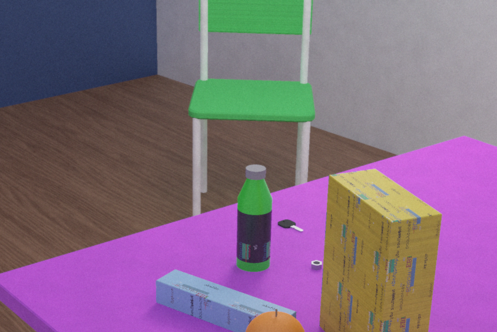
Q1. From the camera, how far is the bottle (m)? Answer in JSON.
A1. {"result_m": 1.41}

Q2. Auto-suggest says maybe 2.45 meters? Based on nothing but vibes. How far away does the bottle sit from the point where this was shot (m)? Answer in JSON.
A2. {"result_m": 1.41}

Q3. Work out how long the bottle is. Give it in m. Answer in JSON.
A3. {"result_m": 0.17}

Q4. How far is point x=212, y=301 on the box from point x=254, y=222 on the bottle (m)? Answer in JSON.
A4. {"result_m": 0.18}

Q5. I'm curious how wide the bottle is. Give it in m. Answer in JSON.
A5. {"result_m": 0.05}

